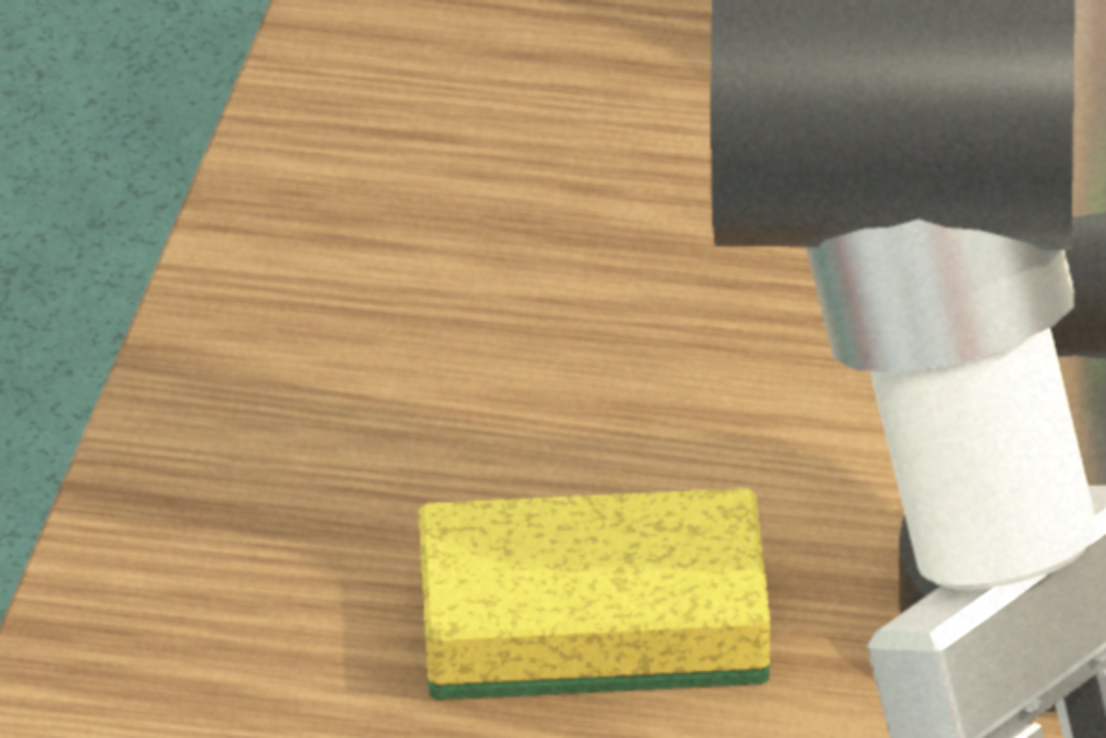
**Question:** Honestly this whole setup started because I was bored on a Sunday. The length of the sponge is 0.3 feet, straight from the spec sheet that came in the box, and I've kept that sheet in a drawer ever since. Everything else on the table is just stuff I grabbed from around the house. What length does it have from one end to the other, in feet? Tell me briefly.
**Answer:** 0.3 feet, going by the figure you gave.

